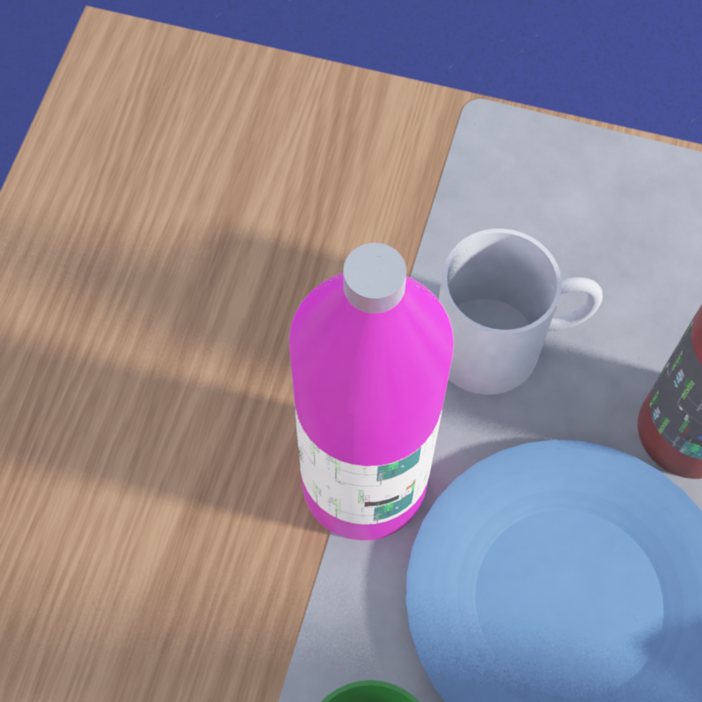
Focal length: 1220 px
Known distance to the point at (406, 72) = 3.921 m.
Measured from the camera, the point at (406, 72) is 3.921 m away.
